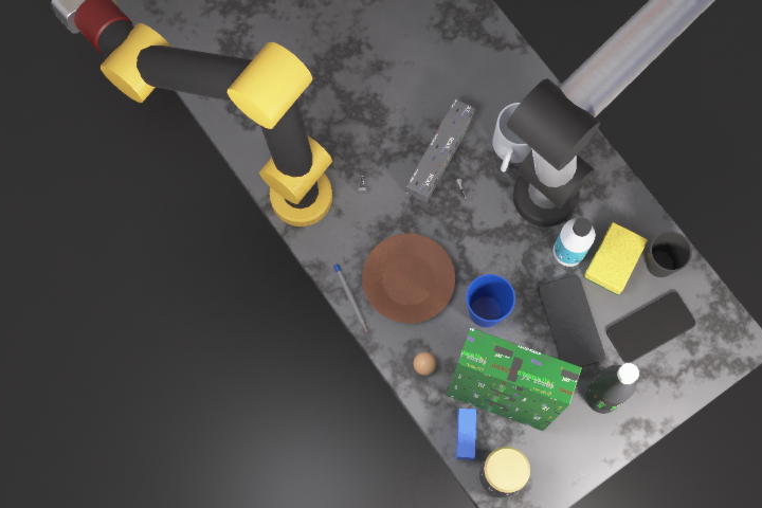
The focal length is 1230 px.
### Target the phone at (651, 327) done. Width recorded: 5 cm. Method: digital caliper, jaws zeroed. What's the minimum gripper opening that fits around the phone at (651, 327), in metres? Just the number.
0.05

